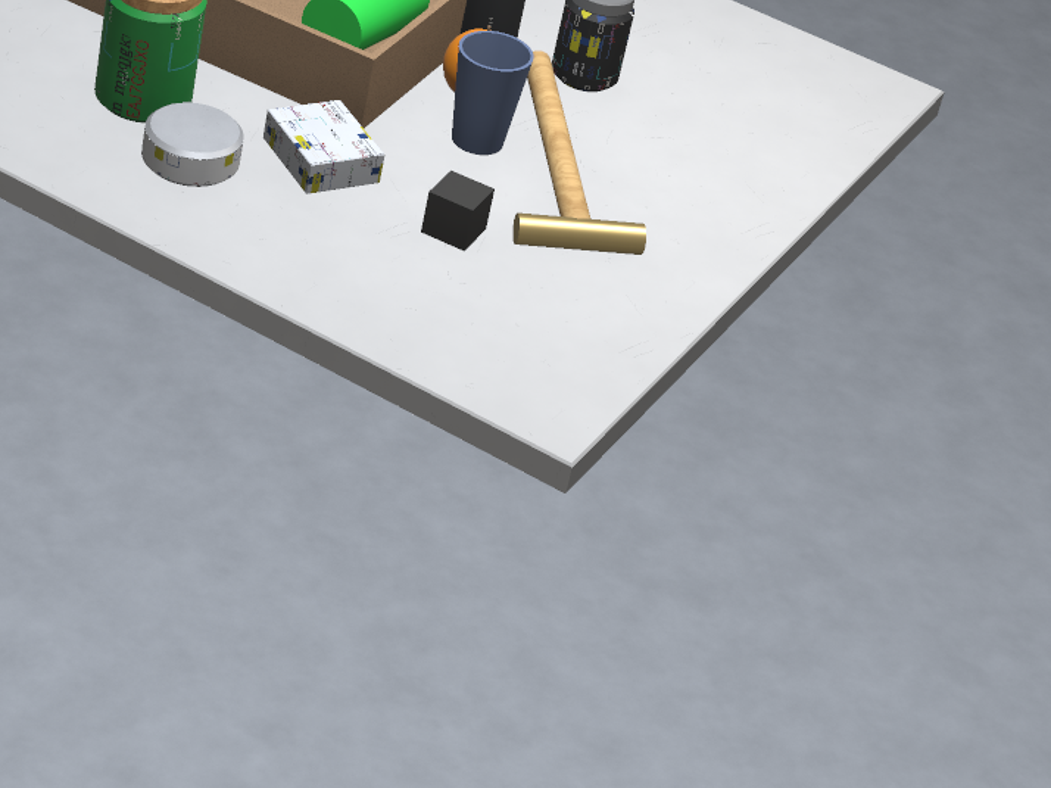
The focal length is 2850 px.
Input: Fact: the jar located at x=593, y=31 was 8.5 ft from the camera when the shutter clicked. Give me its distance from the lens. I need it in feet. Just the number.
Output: 8.5
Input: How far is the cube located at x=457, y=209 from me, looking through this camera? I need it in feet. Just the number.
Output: 7.8
